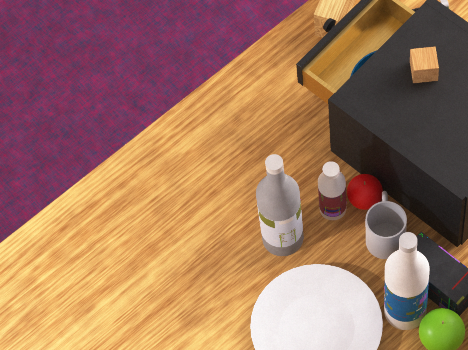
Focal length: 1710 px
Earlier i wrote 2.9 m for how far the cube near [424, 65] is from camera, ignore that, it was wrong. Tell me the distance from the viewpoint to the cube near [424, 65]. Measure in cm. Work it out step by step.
Real span ≈ 4.8 cm
Edges: (410, 66), (437, 63)
Span in the image = sqrt((437 - 410)^2 + (66 - 63)^2) = 27 px
Distance = focal length * real span / span in the image = 1710 * 4.8 / 27 = 304.0 cm
